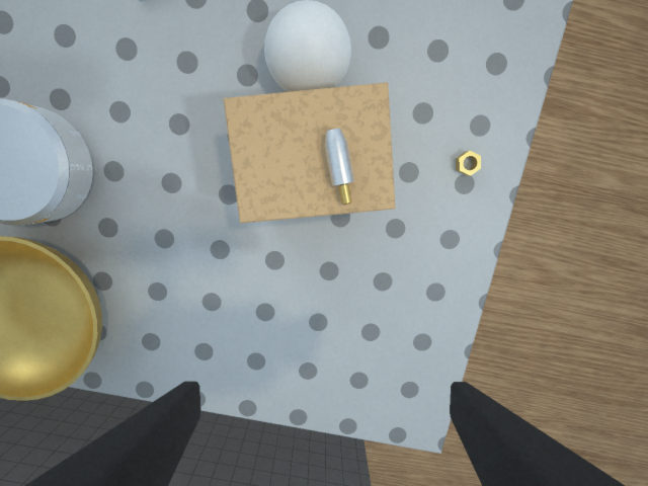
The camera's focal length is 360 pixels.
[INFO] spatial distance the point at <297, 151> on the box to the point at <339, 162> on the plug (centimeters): 2.6
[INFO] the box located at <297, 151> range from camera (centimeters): 19.5
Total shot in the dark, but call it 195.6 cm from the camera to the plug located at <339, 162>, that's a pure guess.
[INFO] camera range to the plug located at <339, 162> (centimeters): 18.4
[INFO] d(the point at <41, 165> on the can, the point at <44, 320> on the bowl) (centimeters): 13.2
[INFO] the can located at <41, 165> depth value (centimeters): 24.5
